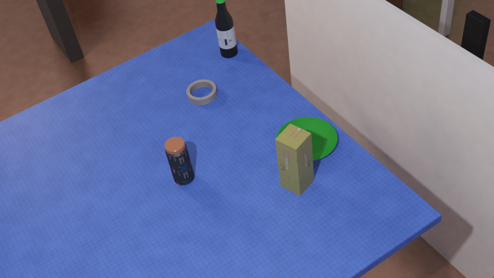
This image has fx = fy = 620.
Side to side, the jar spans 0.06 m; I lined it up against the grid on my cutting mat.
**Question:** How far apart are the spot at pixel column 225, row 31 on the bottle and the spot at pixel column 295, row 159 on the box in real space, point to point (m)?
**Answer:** Straight line: 0.66 m.

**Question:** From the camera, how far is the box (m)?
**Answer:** The camera is 1.62 m from the box.

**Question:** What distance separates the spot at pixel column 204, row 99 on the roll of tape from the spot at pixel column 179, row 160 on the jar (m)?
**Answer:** 0.35 m

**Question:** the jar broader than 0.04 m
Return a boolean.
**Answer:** true

